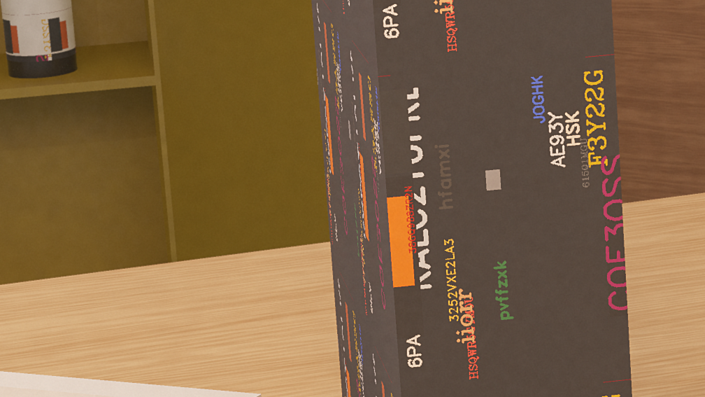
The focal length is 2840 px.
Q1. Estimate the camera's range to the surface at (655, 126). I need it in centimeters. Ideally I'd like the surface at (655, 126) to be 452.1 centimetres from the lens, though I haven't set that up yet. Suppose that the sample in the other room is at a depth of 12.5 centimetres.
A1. 345.9

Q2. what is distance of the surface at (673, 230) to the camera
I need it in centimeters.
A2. 117.3

